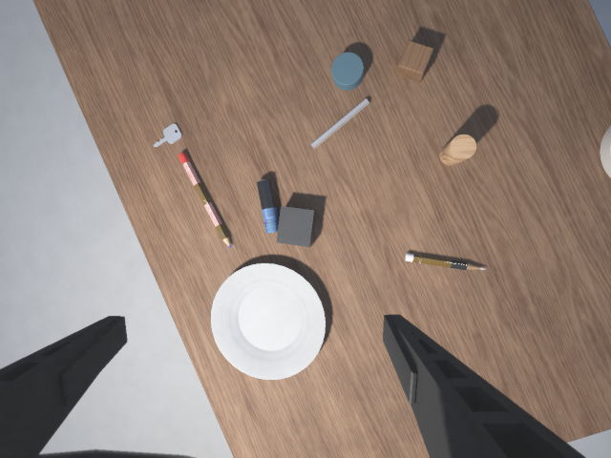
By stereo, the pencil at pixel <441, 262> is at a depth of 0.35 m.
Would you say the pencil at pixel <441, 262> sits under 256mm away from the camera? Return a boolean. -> False
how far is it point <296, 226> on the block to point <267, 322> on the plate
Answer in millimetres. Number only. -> 107
